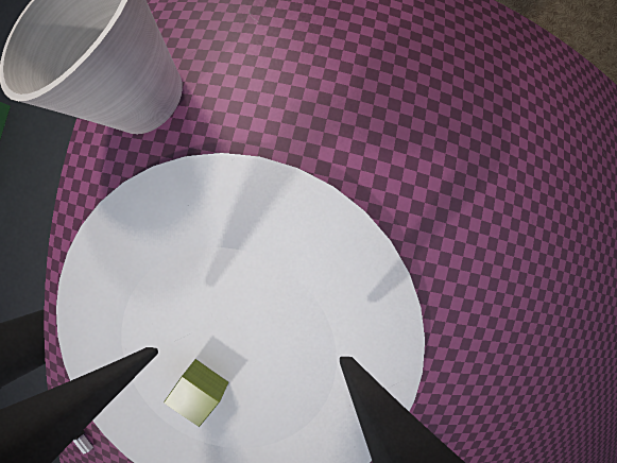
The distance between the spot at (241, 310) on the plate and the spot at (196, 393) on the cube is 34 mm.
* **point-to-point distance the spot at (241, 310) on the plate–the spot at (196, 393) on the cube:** 34 mm
